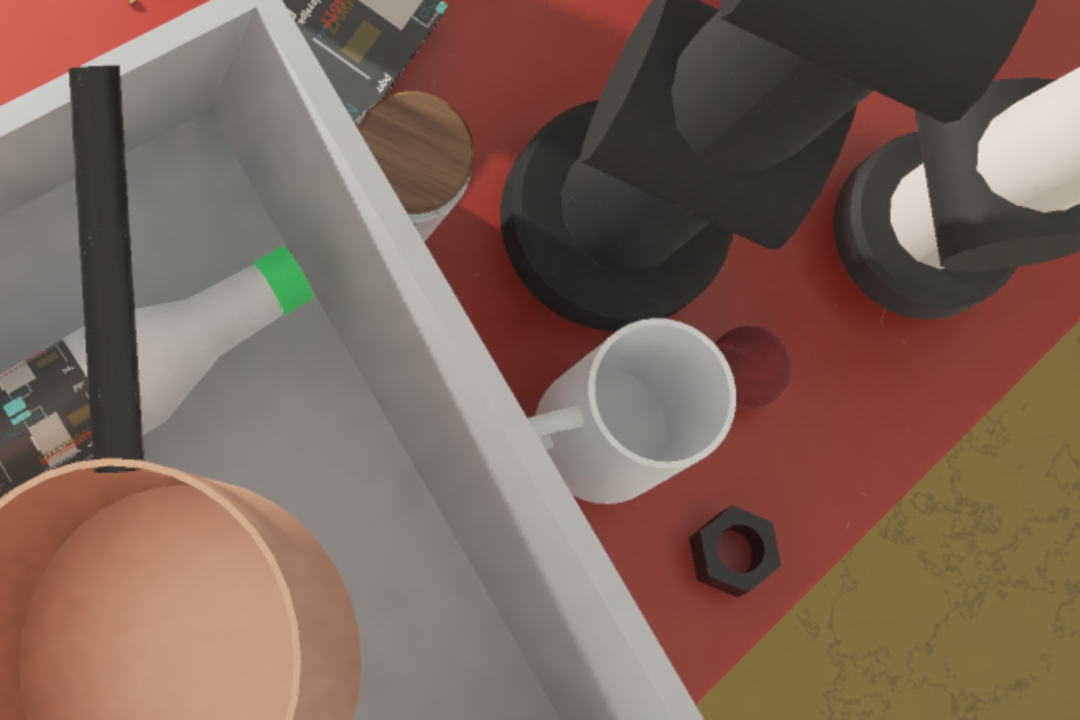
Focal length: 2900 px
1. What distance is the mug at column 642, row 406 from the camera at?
About 1.49 m.
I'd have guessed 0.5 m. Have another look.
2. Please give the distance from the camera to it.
About 1.49 m.
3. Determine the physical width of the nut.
About 0.05 m.
